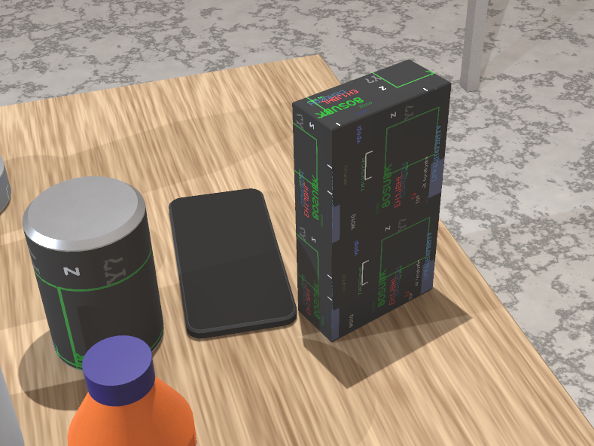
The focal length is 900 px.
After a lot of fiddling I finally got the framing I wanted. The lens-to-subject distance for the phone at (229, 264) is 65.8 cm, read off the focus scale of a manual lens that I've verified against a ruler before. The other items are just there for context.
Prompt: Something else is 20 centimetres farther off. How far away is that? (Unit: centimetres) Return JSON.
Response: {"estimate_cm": 85.8}

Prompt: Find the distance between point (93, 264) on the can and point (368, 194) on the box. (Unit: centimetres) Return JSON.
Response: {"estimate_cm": 16.9}

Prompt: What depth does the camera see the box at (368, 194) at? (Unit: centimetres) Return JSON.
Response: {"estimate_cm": 54.9}

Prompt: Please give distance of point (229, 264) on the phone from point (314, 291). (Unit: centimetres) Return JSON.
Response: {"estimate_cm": 8.8}

